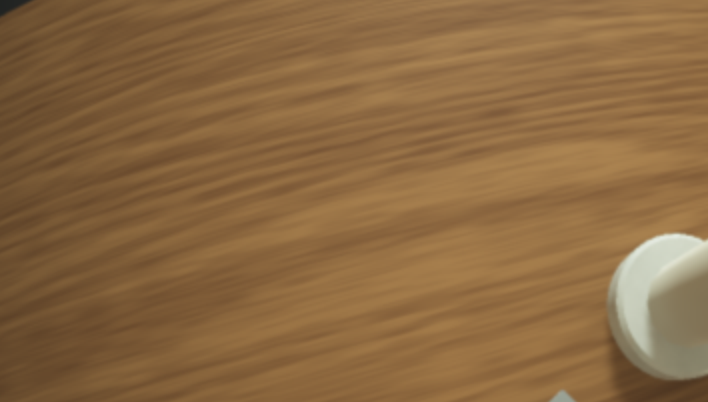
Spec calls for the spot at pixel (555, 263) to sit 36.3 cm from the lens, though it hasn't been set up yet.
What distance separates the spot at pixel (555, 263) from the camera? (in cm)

32.2 cm.

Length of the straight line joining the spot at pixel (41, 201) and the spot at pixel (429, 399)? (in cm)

31.2 cm.

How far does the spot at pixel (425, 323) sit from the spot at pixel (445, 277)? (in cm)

3 cm.

